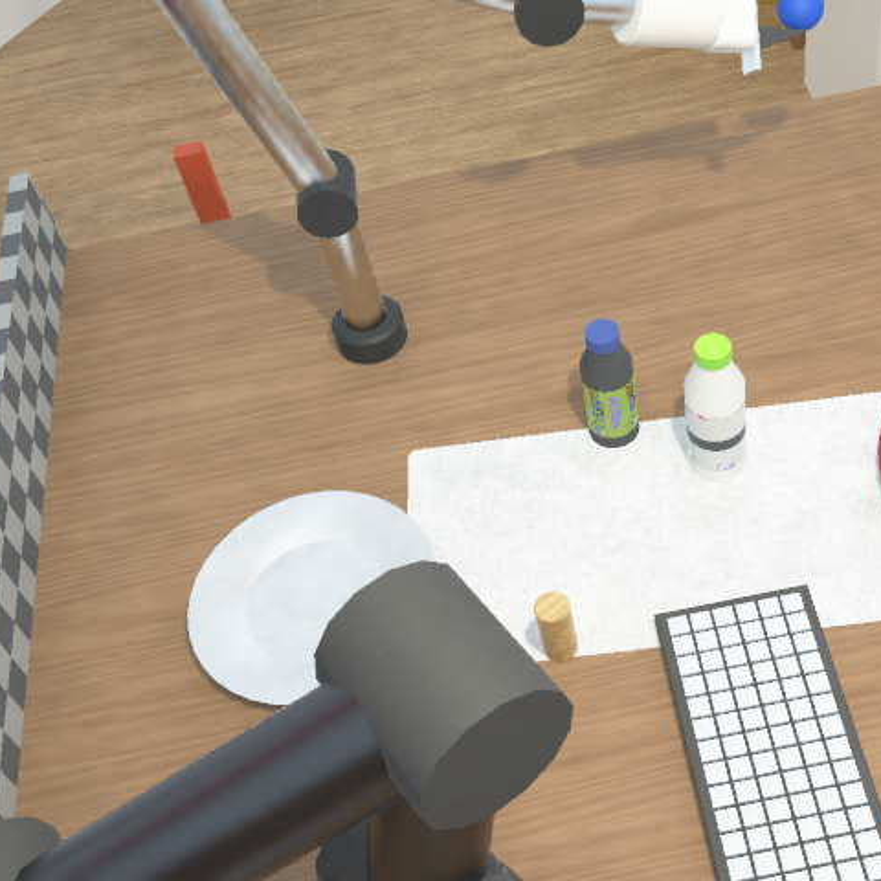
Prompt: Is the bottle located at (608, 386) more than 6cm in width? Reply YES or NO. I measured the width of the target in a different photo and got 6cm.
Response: NO

